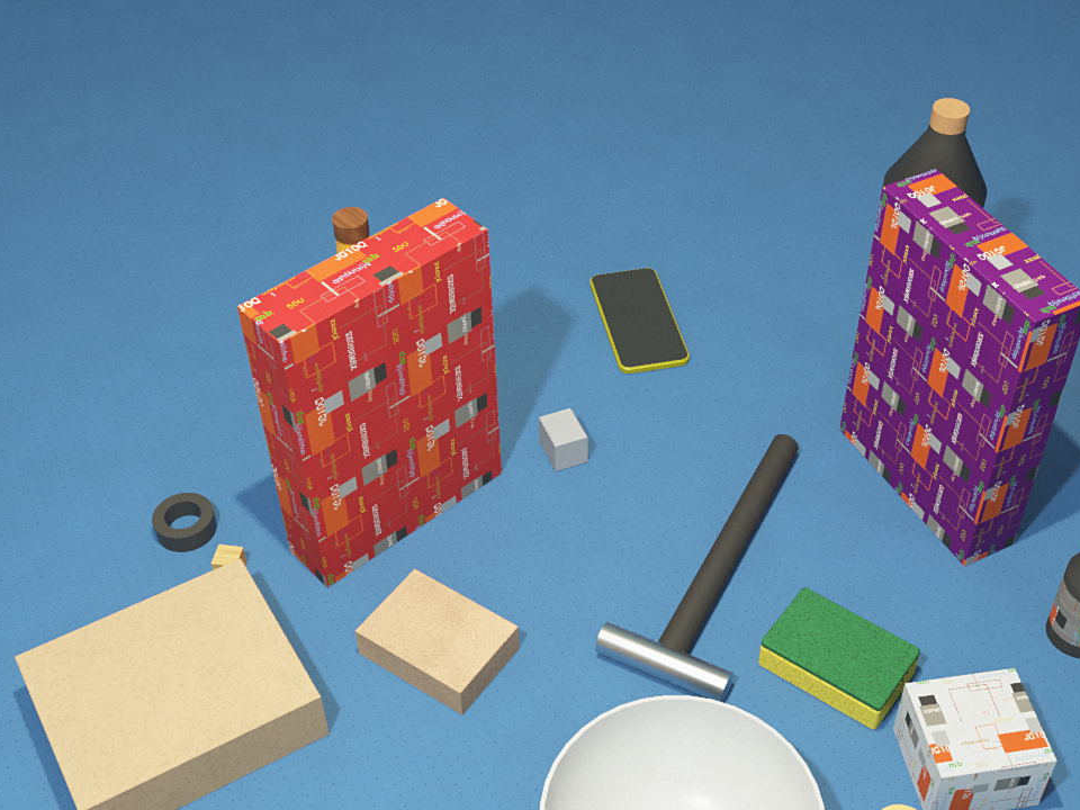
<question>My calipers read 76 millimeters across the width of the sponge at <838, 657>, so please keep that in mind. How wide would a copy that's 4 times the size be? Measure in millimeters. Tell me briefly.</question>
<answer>That comes to 304 millimeters.</answer>
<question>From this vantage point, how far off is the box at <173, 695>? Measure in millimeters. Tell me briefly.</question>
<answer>Depth: 1119 millimeters.</answer>
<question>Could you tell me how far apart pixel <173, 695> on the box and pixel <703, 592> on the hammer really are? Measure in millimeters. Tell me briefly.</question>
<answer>It comes to 431 millimeters.</answer>
